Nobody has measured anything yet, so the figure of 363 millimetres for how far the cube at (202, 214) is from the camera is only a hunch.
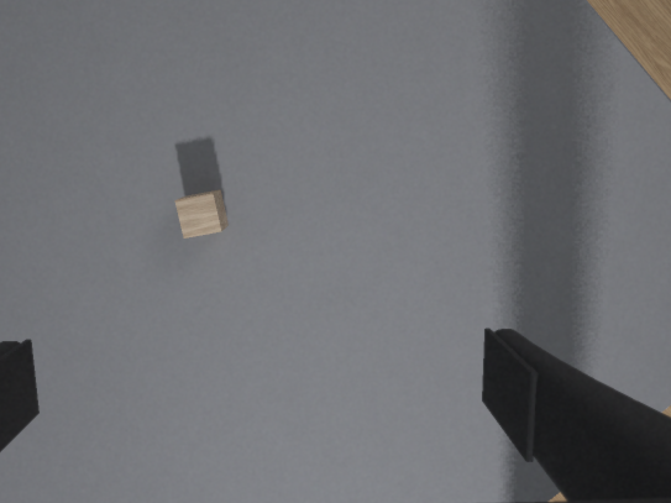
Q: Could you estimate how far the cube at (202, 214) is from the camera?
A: Roughly 375 millimetres from the viewpoint.
